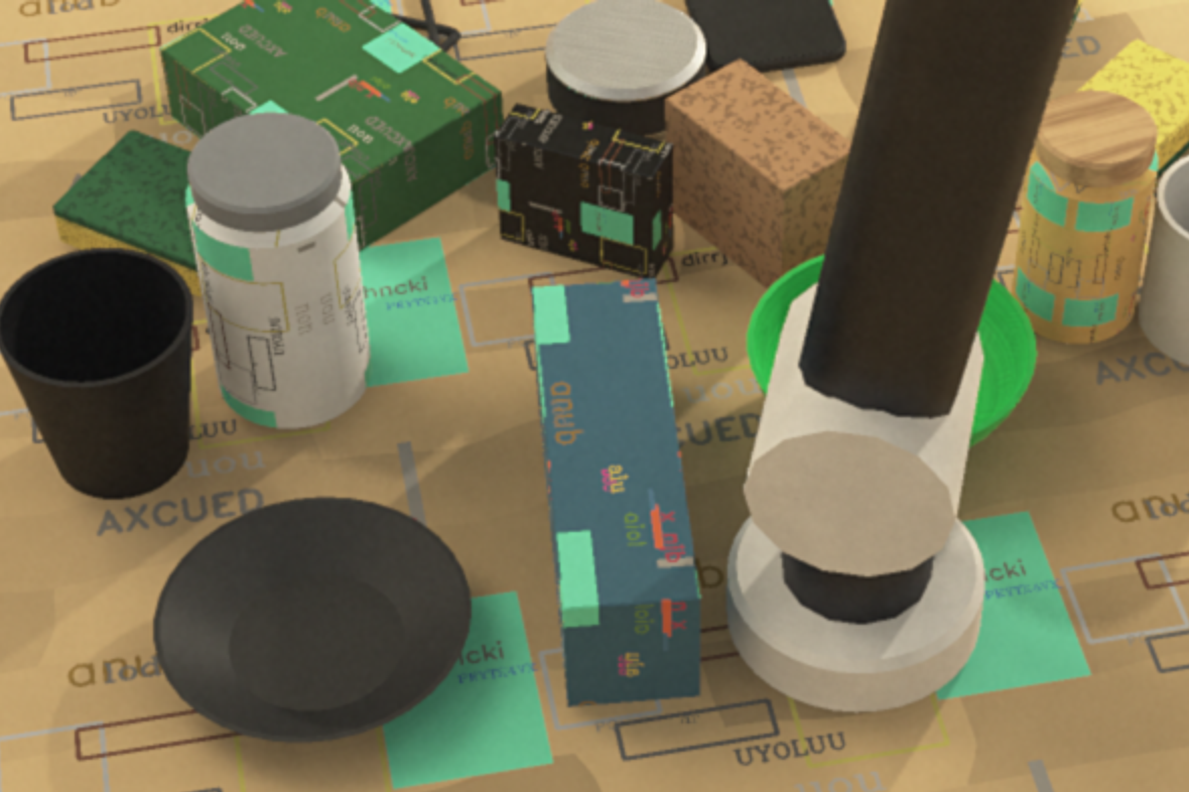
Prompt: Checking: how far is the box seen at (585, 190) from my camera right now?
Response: About 4.6 feet.

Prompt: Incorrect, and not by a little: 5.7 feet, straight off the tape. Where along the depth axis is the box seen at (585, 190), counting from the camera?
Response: That's 5.7 feet.

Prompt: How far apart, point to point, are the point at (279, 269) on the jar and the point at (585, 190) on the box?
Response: Straight line: 0.8 feet.

